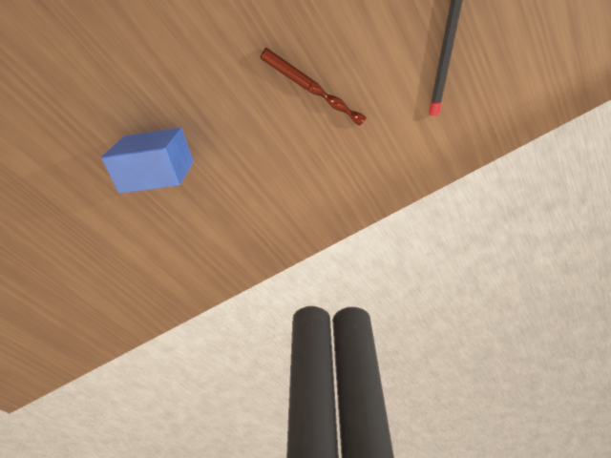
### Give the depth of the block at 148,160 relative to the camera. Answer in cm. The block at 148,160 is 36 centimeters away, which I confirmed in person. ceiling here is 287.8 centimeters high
36 centimeters.

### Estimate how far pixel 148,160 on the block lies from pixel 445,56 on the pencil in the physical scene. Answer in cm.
Roughly 29.9 centimeters.

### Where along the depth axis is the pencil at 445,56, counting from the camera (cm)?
Roughly 35.2 centimeters.

